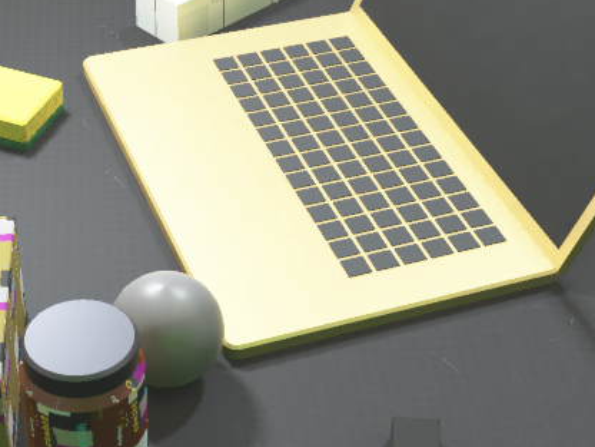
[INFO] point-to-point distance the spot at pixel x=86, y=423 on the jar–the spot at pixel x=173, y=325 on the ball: 12.4 cm
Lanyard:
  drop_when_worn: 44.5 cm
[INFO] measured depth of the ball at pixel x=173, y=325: 75.7 cm
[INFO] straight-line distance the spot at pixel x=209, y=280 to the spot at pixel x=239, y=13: 33 cm
